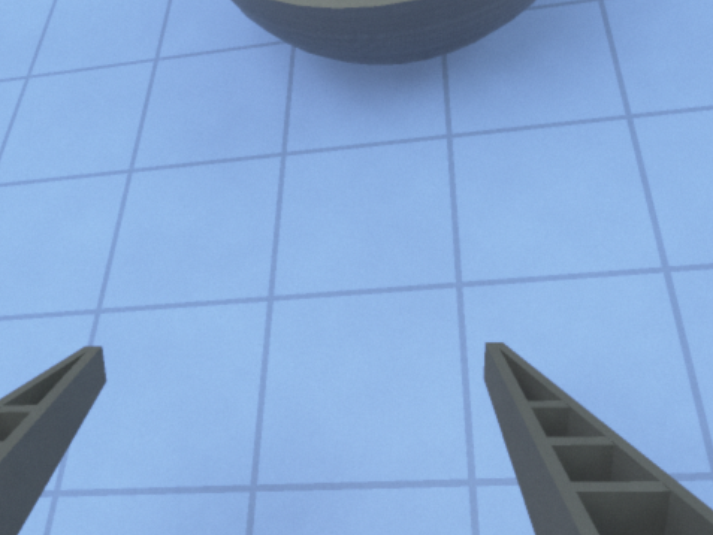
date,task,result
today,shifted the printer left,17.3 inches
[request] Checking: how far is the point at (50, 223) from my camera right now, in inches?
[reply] It's roughly 7.9 inches from the lens.
